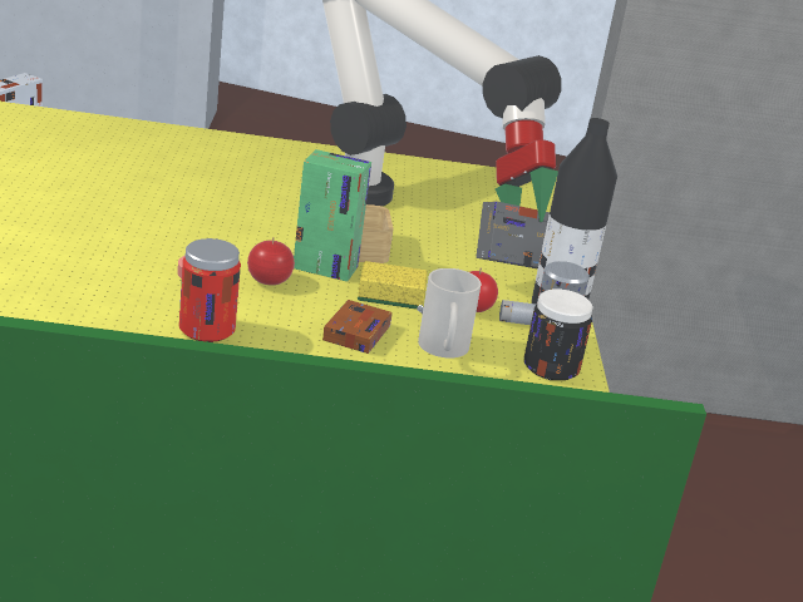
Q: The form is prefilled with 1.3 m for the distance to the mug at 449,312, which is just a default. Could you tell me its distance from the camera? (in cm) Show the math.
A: True size ≈ 7.5 cm
Edges: (423, 308), (475, 317)
Size in pixels = √((475 - 423)² + (317 - 308)²) = 53 px
Focal length ≈ 1240 px
Distance from the camera = focal length × true size / size in pixels = 1240 × 7.5 / 53 = 175.5 cm
